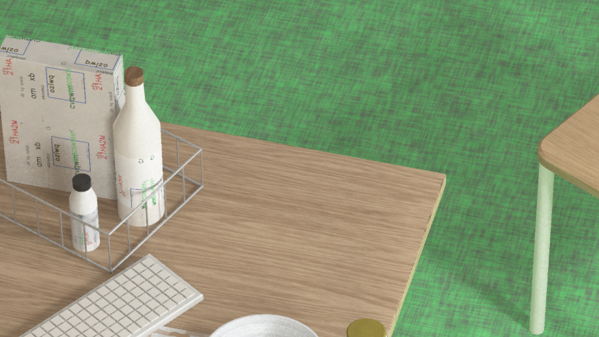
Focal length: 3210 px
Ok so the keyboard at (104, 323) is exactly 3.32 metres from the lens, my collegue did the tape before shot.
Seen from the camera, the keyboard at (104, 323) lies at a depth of 3.32 metres.
